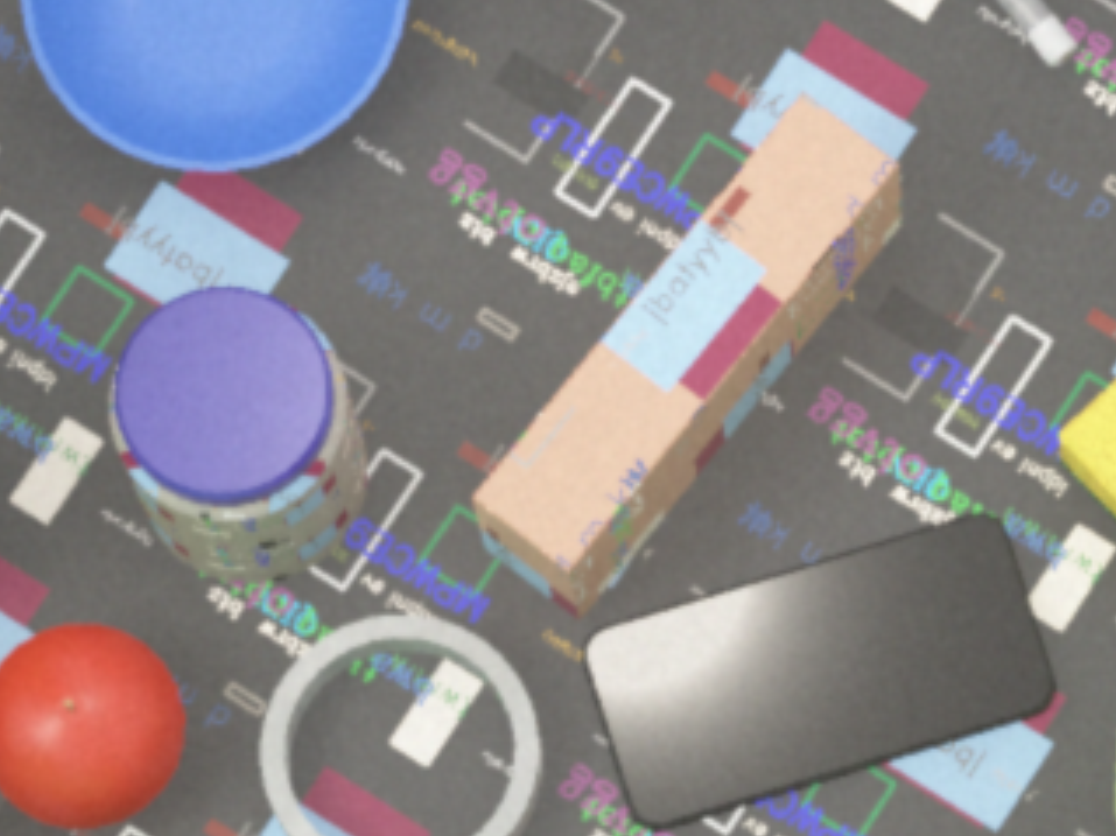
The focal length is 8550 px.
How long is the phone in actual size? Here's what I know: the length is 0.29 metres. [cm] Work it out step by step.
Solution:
Physical span ≈ 29.0 cm (as stated)
So the length is 29.0 cm.
